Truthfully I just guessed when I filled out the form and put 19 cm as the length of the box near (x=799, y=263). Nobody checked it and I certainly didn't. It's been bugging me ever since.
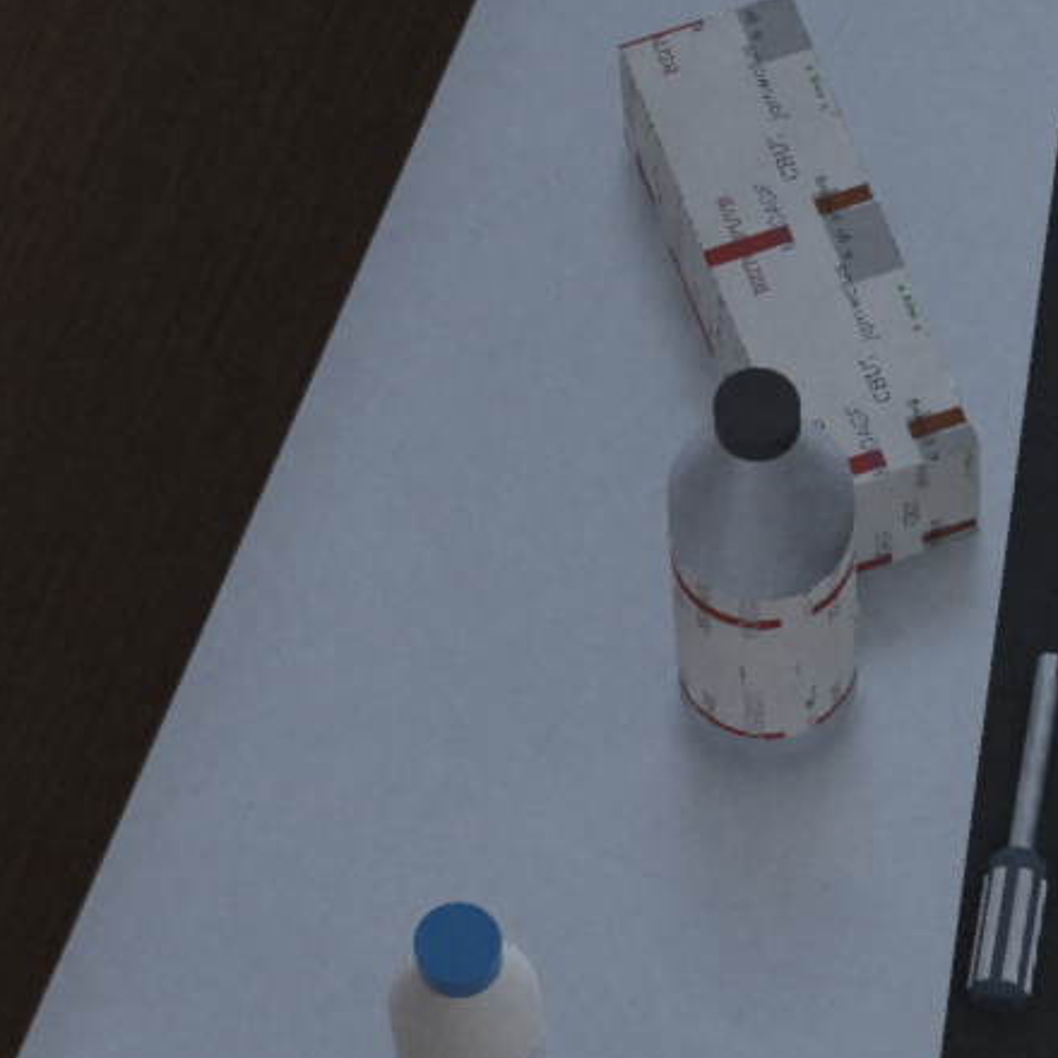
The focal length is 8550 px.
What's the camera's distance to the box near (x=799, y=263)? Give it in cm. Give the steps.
Physical span ≈ 21.5 cm
Edges: (688, 25), (911, 554)
Apparent span = √((911 − 688)² + (554 − 25)²) = 574 px
Distance = focal length × physical span ÷ apparent span = 8550 × 21.5 ÷ 574 = 320.3 cm
